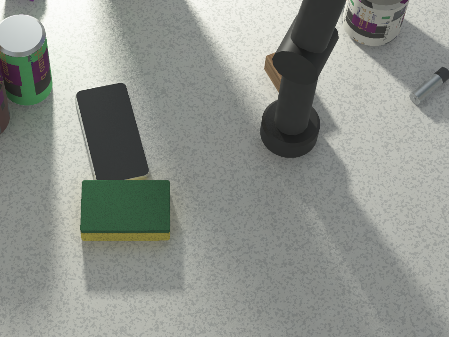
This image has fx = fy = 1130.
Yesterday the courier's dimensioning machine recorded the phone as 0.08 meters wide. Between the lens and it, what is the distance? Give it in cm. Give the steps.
Real size ≈ 8.0 cm (given)
Edge pixels: (85, 141), (138, 128)
Apparent size = √((138 - 85)² + (141 - 128)²) = 55 px
Depth = focal length · real size / apparent size = 1130 · 8.0 / 55 = 164.4 cm
